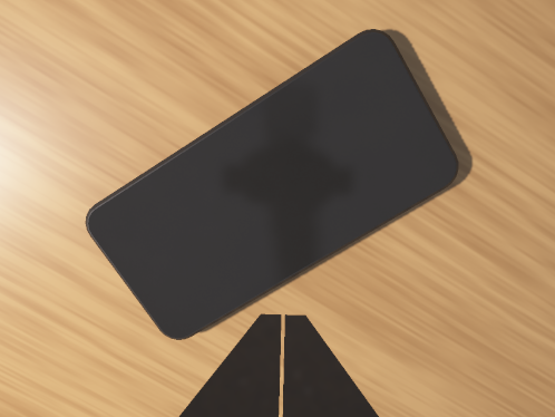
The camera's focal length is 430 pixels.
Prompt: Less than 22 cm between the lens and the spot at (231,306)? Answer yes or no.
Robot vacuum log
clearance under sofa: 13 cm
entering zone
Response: Yes.

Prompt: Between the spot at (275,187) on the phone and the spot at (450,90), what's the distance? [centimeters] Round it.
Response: 8 cm.

